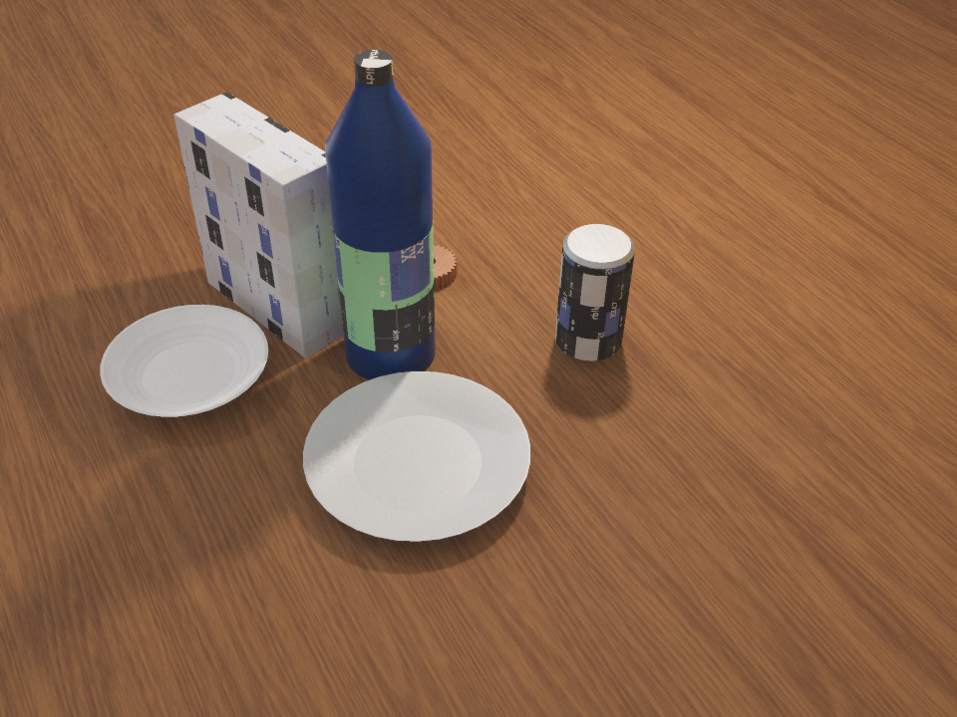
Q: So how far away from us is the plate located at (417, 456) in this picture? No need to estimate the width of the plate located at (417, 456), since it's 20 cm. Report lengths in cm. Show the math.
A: Actual size = 20.0 cm, as given
Endpoints: (303, 456), (529, 456)
Apparent size = 529 - 303 = 226 px
Focal length ≈ 1070 px
Distance = focal length · actual size / apparent size = 1070 · 20.0 / 226 = 94.7 cm
